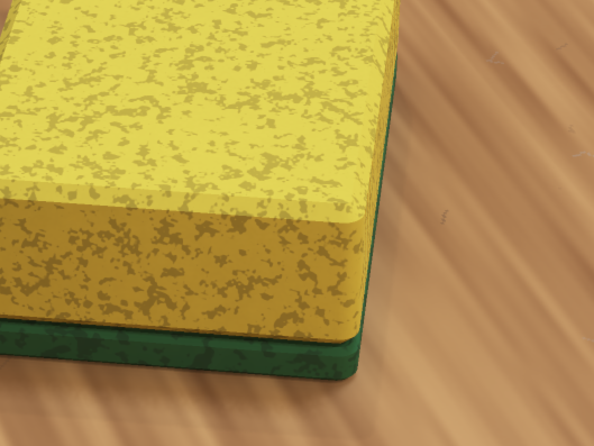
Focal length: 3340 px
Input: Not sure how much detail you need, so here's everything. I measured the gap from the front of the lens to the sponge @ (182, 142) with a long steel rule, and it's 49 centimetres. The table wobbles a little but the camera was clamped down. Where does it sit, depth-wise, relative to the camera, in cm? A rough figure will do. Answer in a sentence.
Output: That's 49 centimetres.
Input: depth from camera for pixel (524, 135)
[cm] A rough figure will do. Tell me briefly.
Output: 55 centimetres from the camera.
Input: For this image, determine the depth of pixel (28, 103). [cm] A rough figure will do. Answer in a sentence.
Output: The camera is 50 centimetres from pixel (28, 103).
